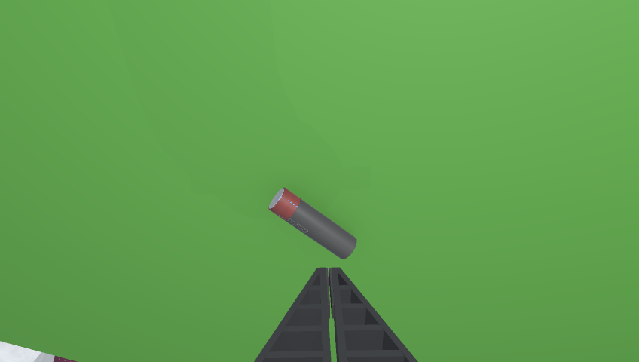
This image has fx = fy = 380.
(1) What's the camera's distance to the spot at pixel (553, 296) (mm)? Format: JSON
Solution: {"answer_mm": 242}
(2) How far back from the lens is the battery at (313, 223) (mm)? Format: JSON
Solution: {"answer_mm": 199}
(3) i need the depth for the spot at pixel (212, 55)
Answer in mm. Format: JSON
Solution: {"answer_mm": 178}
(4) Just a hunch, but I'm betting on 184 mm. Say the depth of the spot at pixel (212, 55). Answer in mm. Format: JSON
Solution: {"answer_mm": 178}
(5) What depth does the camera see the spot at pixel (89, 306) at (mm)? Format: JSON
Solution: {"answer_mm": 229}
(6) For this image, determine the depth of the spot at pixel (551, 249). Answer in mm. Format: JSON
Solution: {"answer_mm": 228}
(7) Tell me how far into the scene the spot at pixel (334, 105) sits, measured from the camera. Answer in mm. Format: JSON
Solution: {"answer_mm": 190}
